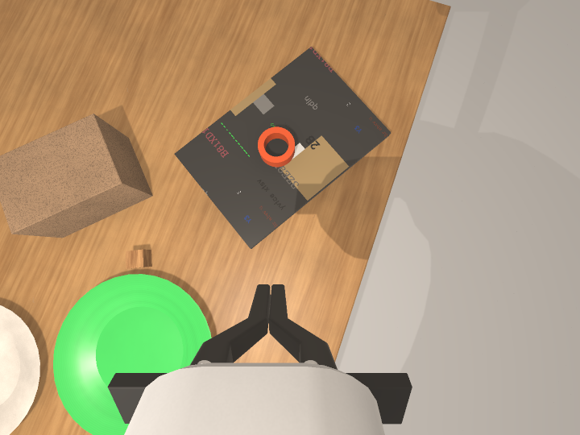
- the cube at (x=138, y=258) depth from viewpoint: 37.8 centimeters
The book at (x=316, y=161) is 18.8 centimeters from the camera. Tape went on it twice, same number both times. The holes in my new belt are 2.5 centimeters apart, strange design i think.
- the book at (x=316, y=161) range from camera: 18.8 centimeters
